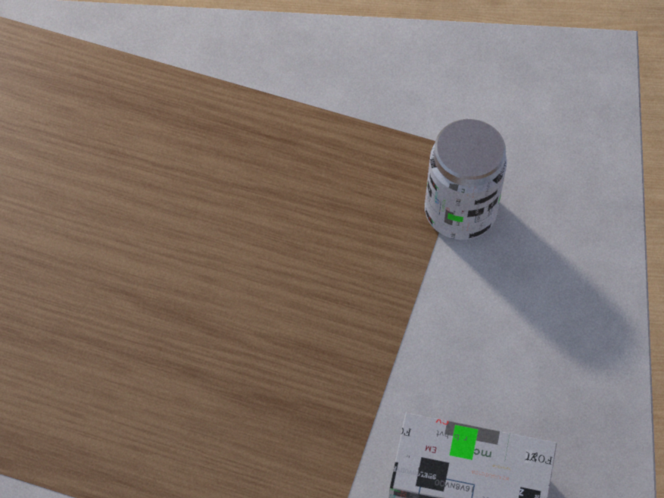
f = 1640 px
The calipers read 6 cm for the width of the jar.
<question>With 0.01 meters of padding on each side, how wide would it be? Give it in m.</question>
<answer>0.08 meters.</answer>
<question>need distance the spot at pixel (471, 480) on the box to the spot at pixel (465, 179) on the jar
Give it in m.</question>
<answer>0.24 meters.</answer>
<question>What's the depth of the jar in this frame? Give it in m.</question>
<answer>1.3 meters.</answer>
